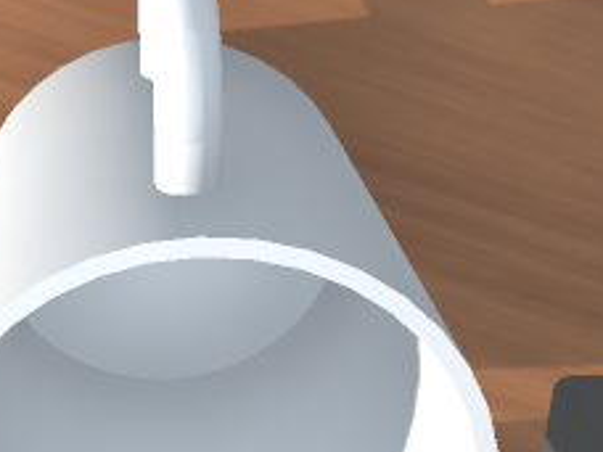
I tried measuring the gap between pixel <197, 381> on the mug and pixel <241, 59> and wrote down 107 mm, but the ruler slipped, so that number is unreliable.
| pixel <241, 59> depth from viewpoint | 243 mm |
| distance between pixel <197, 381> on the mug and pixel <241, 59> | 81 mm |
